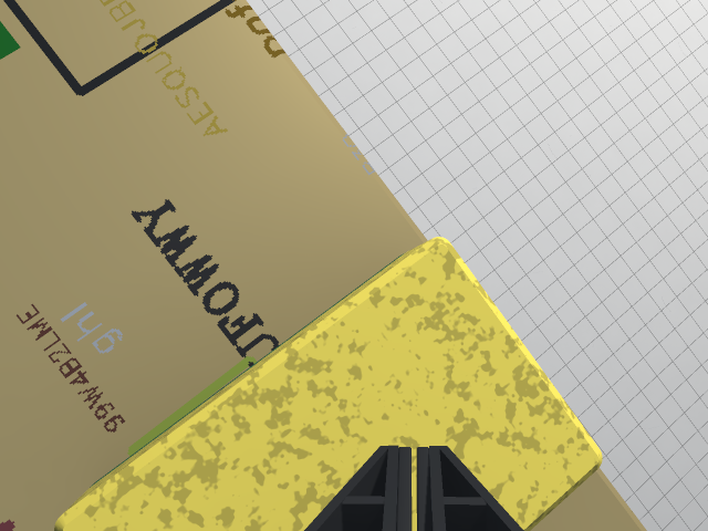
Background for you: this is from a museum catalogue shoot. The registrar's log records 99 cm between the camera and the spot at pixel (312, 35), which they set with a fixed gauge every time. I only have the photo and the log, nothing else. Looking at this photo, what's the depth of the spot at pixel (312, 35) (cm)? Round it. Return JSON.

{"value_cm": 99}

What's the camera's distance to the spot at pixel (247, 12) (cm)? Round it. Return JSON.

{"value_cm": 21}

